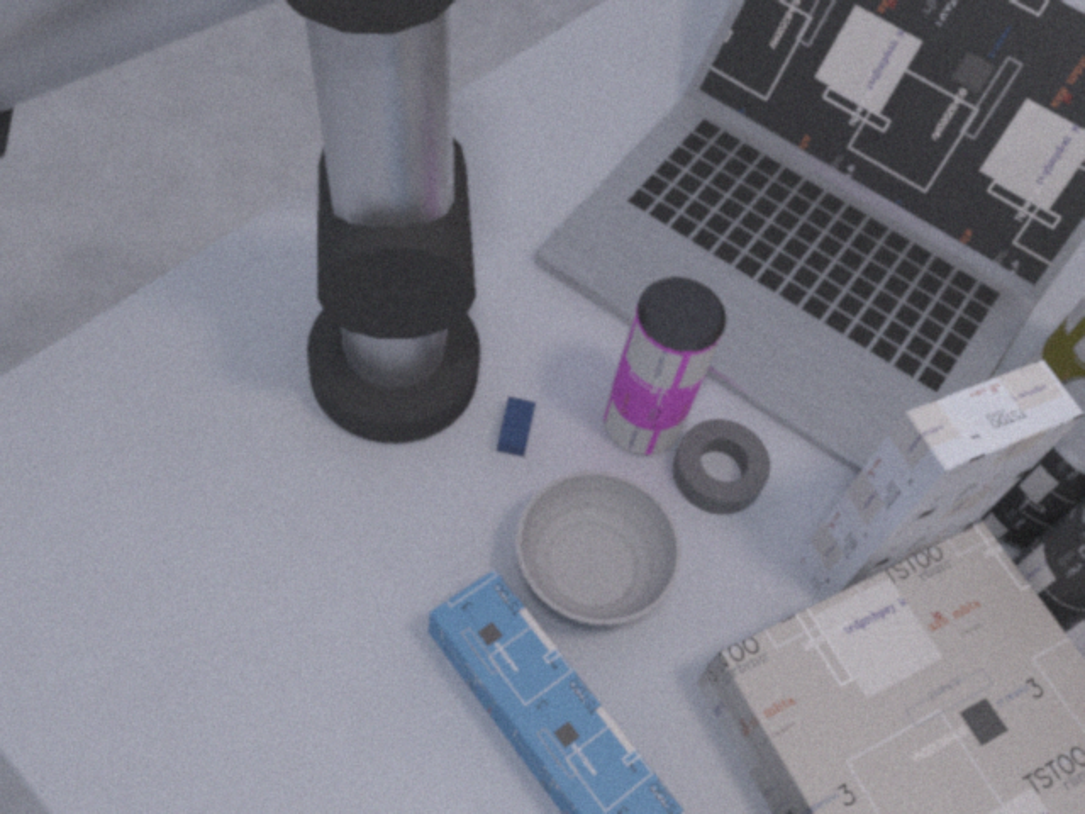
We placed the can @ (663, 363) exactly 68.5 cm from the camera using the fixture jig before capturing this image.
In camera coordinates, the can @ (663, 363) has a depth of 68.5 cm.
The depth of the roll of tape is 77.9 cm.
